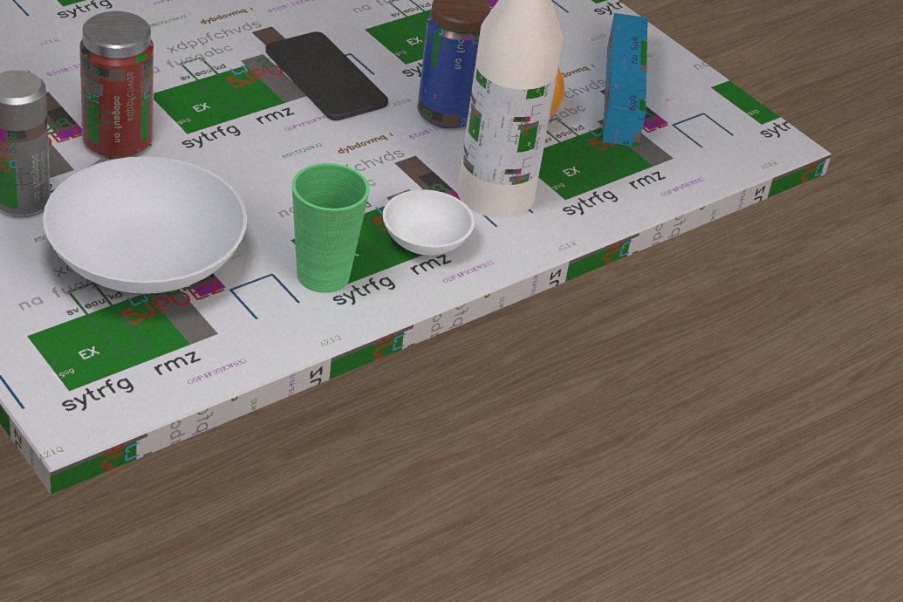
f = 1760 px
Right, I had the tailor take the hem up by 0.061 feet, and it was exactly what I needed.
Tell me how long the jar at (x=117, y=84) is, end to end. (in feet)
My estimate is 0.5 feet.
